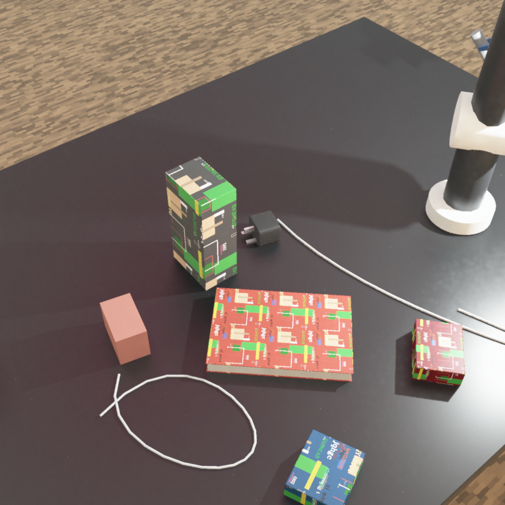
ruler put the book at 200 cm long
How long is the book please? Roughly 204 mm. The 200 cm figure must have the wrong number or unit.
